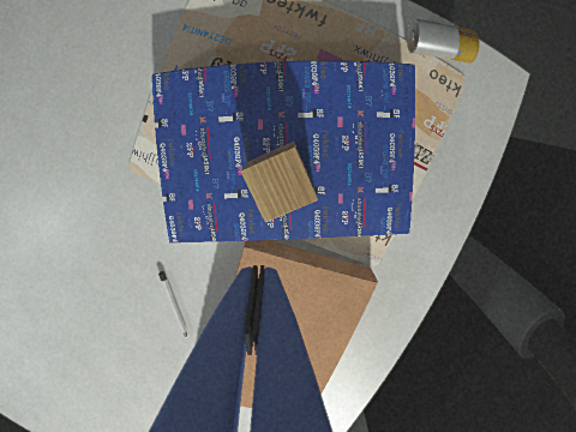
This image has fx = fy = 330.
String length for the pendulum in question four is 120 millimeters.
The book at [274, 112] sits 259 millimeters from the camera.
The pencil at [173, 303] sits 345 millimeters from the camera.
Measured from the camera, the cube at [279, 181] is 234 millimeters away.
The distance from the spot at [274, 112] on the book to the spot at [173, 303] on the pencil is 229 millimeters.
